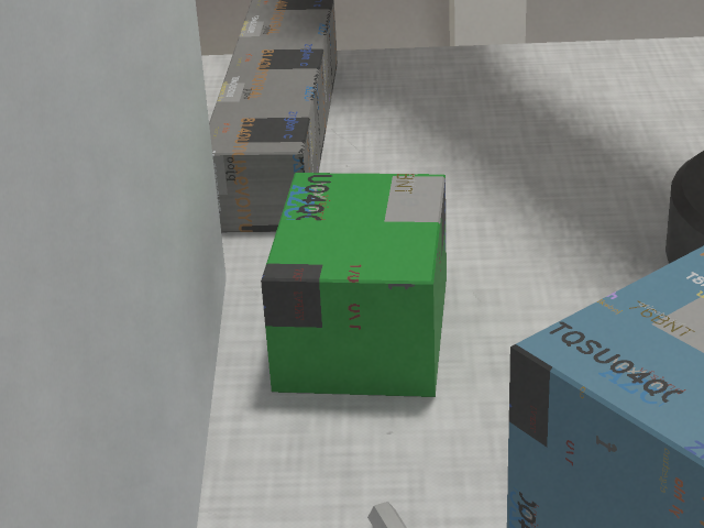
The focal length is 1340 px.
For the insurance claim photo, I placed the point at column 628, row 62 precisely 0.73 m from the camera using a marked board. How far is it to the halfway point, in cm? 36.5 centimetres
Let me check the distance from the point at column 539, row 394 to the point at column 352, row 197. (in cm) 22.8 centimetres
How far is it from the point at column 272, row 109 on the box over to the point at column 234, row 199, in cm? 5.1 centimetres
